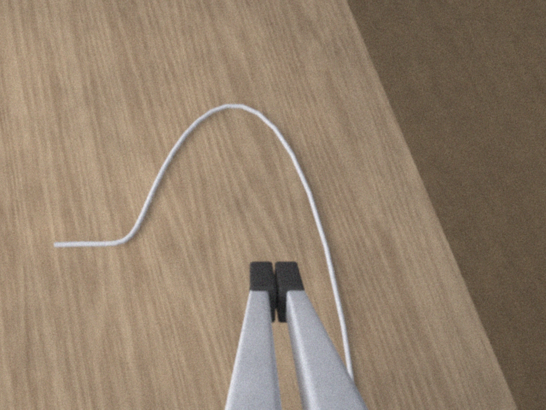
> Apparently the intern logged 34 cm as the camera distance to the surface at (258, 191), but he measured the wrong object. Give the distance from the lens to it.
36 cm
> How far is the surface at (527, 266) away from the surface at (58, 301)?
121 cm
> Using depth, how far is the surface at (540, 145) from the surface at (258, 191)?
126 cm
